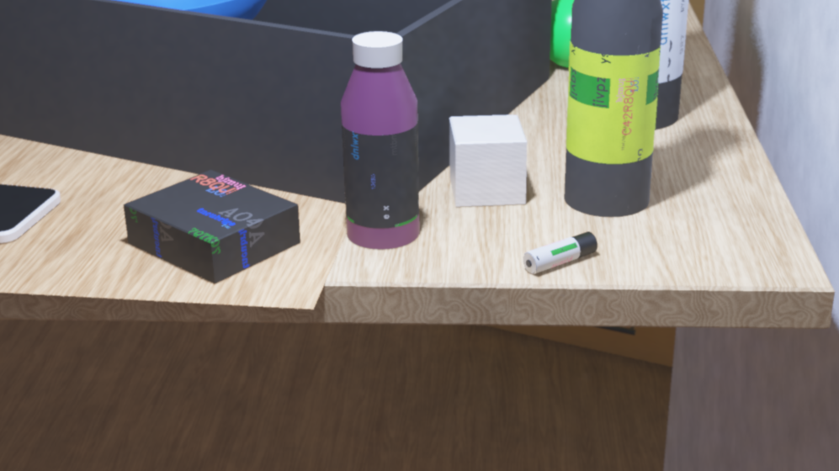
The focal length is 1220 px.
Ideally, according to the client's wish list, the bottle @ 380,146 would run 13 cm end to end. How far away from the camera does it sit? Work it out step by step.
True size ≈ 13.8 cm
Edge pixels: (376, 32), (384, 249)
Size in pixels = √((384 − 376)² + (249 − 32)²) = 217 px
Distance = focal length × true size / size in pixels = 1220 × 13.8 / 217 = 77.6 cm
